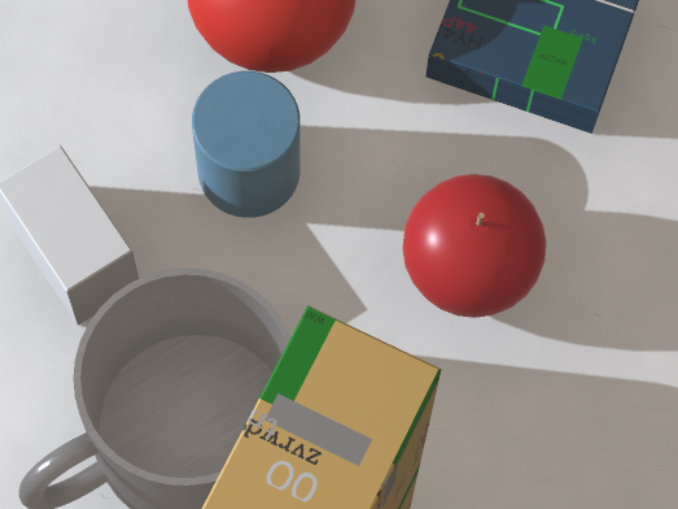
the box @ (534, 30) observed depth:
986 mm
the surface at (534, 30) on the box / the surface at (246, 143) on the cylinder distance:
153 mm
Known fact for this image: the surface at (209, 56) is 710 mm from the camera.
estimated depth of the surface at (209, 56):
710 mm
